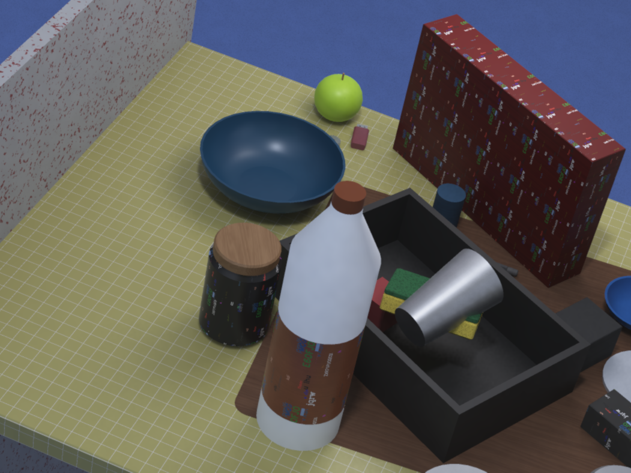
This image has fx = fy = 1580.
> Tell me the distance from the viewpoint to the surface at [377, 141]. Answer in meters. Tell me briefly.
The surface at [377, 141] is at a depth of 2.05 metres.
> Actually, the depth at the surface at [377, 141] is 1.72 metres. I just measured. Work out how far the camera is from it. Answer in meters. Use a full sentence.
The camera sees the surface at [377, 141] at a depth of 1.72 metres.
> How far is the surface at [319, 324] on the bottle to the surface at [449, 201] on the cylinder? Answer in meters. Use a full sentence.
Between the surface at [319, 324] on the bottle and the surface at [449, 201] on the cylinder, the distance is 0.37 metres.
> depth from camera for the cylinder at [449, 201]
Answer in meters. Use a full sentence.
In camera coordinates, the cylinder at [449, 201] has a depth of 1.6 metres.
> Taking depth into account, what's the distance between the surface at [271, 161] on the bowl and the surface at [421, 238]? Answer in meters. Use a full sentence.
A straight line from the surface at [271, 161] on the bowl to the surface at [421, 238] would be 0.19 metres long.
